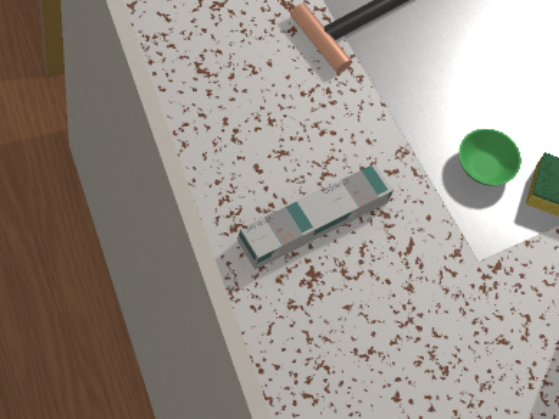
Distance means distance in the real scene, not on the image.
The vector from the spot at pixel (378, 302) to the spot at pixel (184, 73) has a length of 0.41 m.
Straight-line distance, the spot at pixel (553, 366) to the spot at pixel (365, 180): 0.34 m.
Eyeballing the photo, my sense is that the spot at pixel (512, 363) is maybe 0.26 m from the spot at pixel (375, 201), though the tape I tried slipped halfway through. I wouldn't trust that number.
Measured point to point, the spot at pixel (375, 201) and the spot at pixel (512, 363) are 0.27 m apart.
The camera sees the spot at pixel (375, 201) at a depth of 1.6 m.
